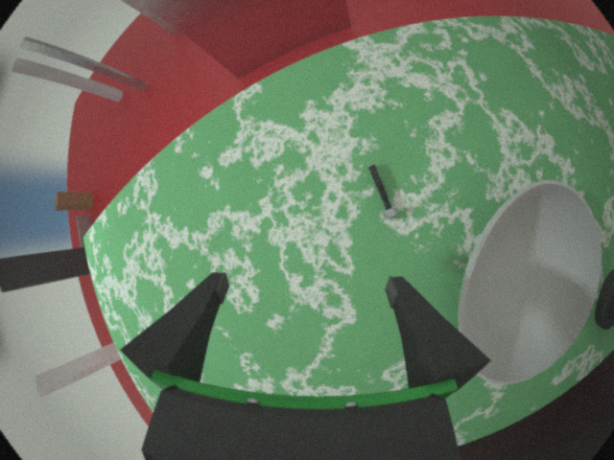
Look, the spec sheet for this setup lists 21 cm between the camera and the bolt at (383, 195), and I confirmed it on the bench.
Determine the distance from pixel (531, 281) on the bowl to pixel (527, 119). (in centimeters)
19.3
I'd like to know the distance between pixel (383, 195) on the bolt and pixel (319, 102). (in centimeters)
12.8
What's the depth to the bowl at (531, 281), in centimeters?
16.7
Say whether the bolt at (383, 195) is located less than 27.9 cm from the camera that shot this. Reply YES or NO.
YES
